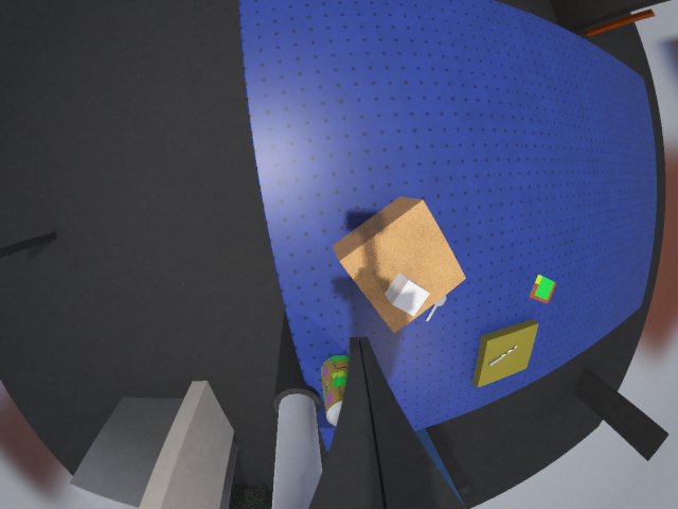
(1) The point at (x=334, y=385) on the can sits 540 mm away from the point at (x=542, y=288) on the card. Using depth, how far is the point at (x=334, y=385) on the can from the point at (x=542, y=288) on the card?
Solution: Straight line: 540 mm.
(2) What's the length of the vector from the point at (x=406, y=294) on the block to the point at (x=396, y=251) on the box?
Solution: It comes to 60 mm.
